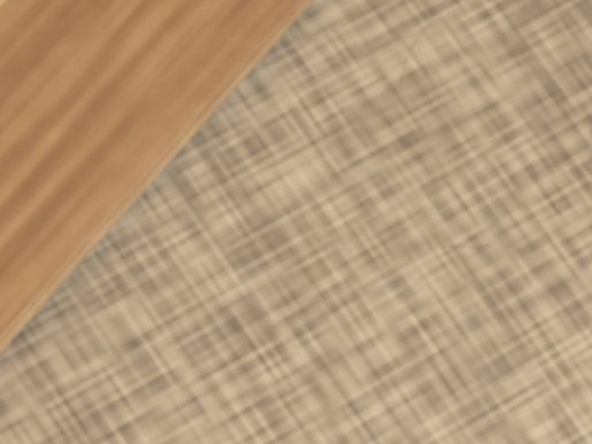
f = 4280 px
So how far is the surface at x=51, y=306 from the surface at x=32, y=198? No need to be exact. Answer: Approximately 1 in.
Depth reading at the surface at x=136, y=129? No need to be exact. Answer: Approximately 33 in.
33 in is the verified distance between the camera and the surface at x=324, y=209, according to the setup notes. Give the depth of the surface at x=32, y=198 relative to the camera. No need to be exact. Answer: Approximately 32 in.
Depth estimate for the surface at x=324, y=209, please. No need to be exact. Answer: 33 in.
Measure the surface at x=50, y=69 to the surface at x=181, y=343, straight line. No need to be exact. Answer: Approximately 2 in.
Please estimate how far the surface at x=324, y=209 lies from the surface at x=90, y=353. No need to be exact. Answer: Approximately 2 in.
